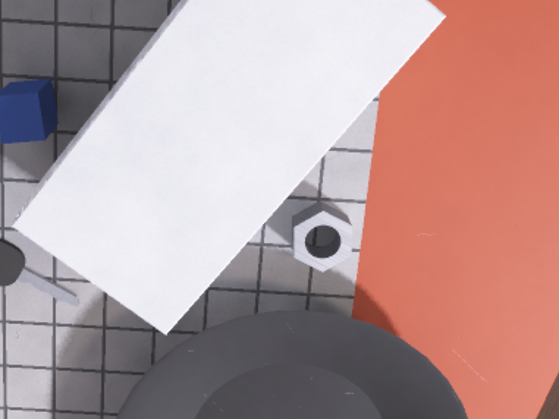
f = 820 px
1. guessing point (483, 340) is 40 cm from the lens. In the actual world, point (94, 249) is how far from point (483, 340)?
19.9 cm
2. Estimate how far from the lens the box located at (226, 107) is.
30.3 cm
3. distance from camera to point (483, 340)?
41 cm
